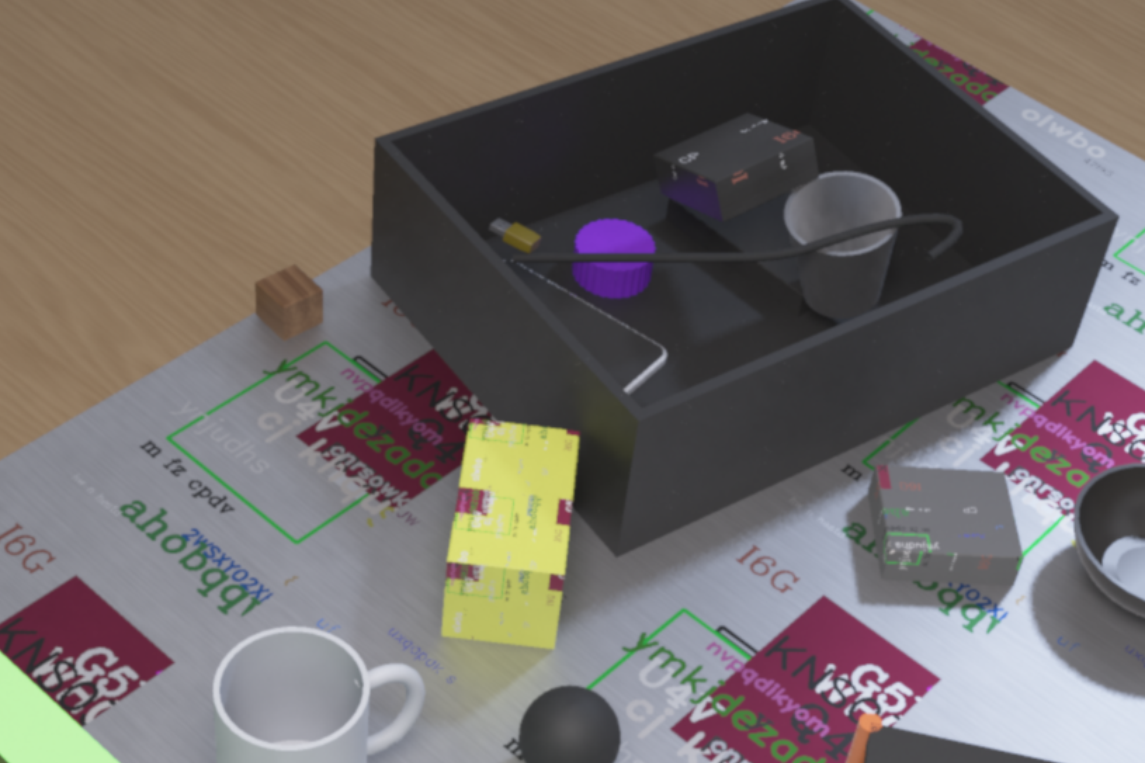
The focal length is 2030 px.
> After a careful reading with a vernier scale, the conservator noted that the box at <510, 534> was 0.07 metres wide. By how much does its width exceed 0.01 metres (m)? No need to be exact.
0.06 metres
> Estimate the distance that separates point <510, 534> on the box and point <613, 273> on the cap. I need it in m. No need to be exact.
Approximately 0.32 metres
